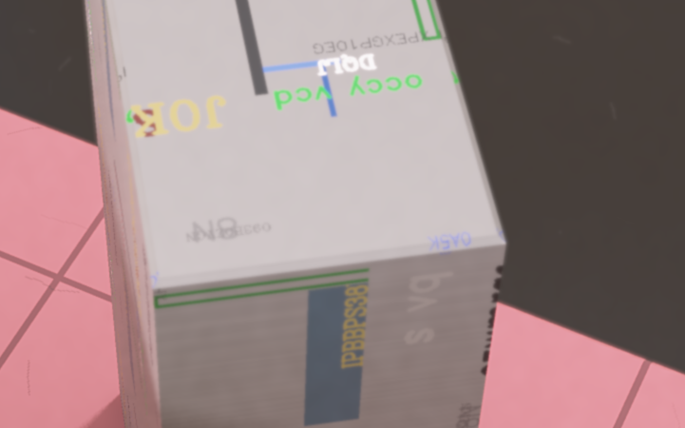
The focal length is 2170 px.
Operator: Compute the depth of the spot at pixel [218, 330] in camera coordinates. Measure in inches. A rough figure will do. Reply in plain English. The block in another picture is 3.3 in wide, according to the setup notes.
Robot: 9 in.
